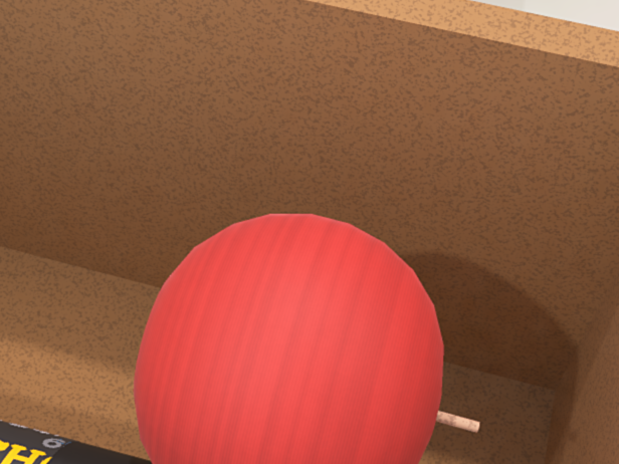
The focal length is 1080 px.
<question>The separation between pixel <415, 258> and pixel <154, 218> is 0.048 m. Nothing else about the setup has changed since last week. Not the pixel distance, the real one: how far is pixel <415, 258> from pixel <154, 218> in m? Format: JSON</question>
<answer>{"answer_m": 0.048}</answer>
